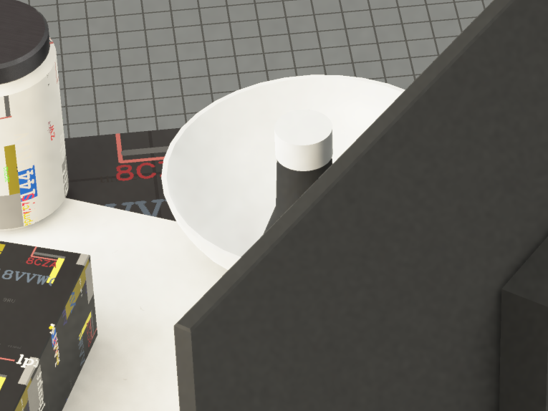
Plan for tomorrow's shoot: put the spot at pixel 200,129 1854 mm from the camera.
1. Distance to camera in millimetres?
1905 mm
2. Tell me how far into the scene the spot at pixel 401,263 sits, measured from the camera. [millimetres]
1328 mm
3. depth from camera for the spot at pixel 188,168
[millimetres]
1893 mm
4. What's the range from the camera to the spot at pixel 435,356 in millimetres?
1394 mm
